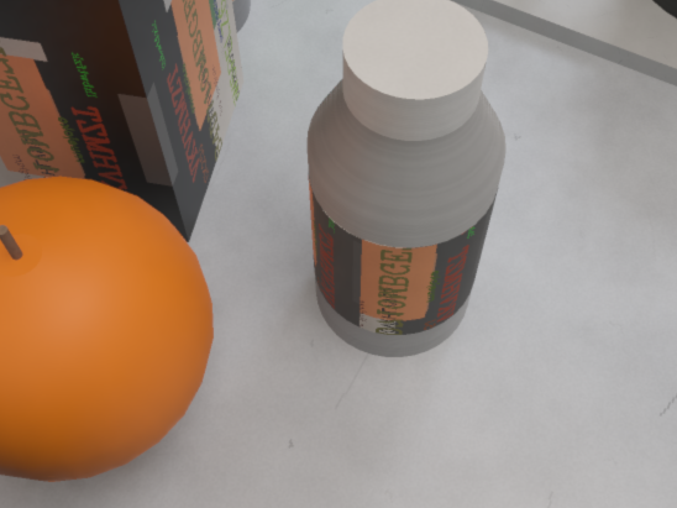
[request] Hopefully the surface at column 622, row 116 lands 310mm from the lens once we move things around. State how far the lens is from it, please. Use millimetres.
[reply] 301
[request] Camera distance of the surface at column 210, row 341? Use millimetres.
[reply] 222
